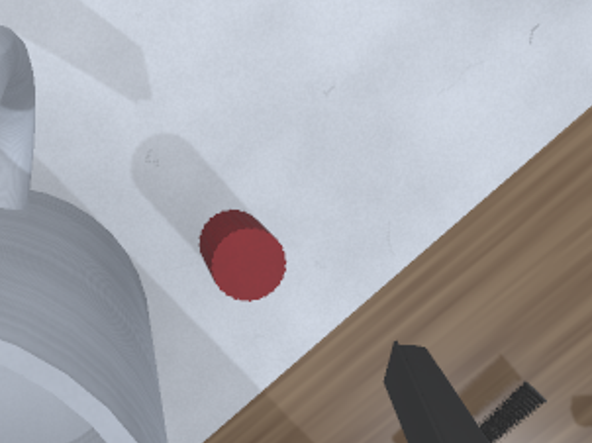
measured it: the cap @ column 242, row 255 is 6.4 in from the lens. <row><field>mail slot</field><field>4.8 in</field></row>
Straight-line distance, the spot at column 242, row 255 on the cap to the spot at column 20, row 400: 2.9 in.
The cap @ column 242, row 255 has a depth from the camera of 6.4 in.
